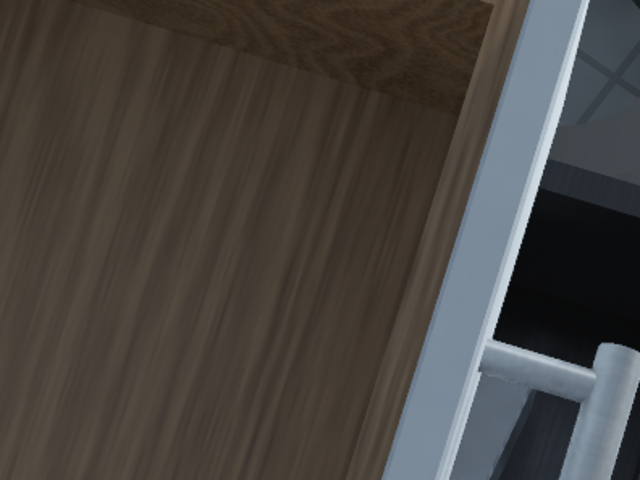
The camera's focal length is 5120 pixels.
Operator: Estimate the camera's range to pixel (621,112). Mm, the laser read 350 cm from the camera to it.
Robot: Relative to the camera, pixel (621,112) sits at a depth of 350 cm.
